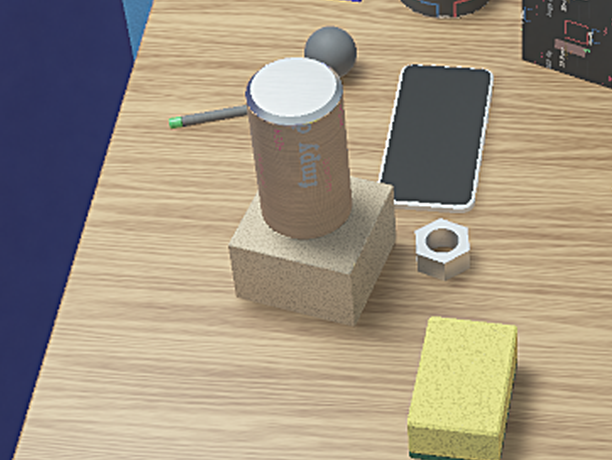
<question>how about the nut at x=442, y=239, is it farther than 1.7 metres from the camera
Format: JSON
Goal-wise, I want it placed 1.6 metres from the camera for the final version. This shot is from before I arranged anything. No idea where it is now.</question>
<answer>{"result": false}</answer>
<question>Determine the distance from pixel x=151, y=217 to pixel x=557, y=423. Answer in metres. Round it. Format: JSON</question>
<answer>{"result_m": 0.4}</answer>
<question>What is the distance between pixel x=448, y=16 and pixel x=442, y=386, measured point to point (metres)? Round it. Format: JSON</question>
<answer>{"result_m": 0.4}</answer>
